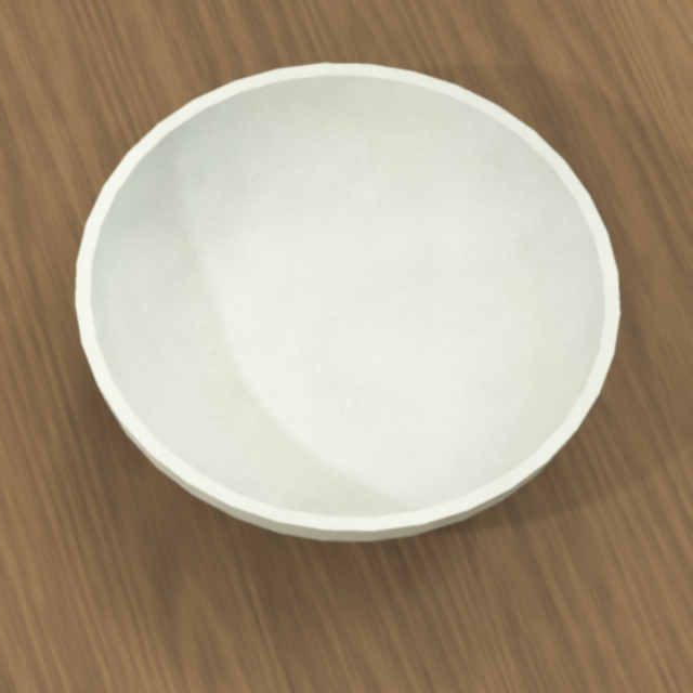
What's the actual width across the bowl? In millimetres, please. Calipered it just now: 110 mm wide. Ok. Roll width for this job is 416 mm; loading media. 110
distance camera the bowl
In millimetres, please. 751
